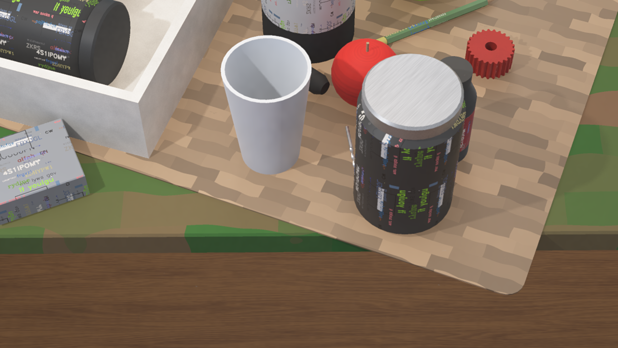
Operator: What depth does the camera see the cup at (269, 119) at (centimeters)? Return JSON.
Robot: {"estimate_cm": 91.8}
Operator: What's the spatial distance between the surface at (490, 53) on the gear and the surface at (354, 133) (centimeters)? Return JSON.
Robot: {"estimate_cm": 14.9}
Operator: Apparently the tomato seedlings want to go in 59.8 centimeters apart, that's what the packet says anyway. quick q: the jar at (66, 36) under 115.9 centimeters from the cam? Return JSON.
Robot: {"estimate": true}
